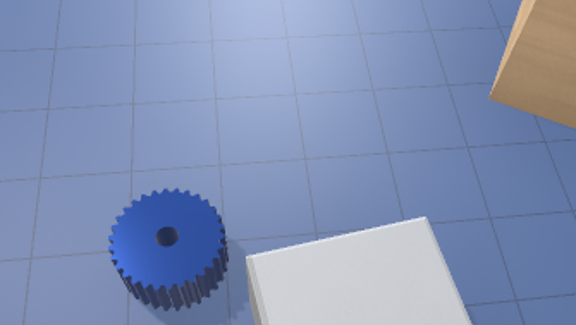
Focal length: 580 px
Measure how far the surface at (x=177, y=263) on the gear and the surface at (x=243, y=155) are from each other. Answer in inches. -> around 2 in
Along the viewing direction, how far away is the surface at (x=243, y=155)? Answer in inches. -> around 7.3 in
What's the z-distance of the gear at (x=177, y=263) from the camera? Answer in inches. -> around 5.8 in
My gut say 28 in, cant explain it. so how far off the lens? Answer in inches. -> around 5.8 in
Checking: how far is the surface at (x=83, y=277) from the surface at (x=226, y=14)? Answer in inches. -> around 4.4 in
